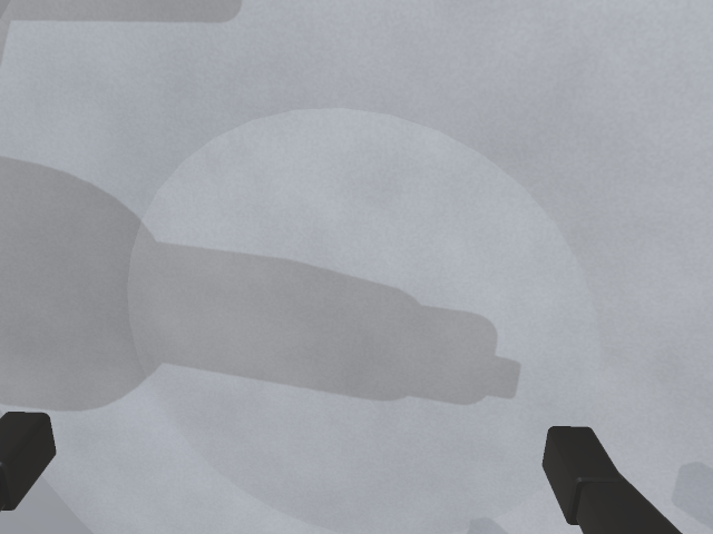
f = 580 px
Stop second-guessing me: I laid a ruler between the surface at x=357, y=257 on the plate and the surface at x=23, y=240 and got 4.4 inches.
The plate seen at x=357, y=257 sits 6.9 inches from the camera.
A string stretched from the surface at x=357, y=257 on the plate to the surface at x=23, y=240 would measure 4.4 inches.
